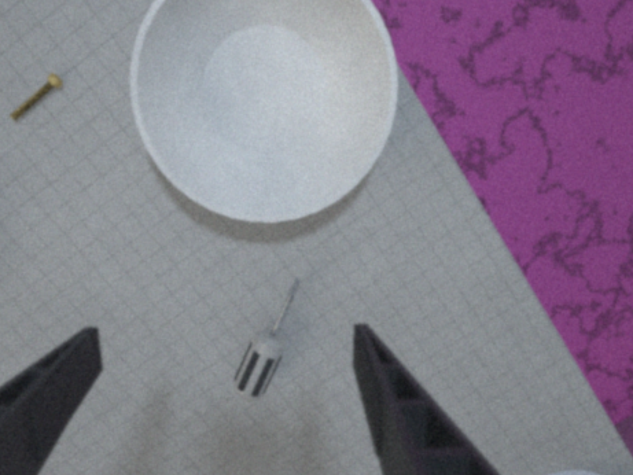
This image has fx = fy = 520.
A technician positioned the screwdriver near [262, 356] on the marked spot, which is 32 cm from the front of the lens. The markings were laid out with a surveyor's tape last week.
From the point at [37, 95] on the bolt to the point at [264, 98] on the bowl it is 12.6 cm.
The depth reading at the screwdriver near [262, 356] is 32 cm.
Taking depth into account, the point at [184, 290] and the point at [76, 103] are 12.7 cm apart.
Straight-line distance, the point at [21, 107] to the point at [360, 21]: 19.1 cm.
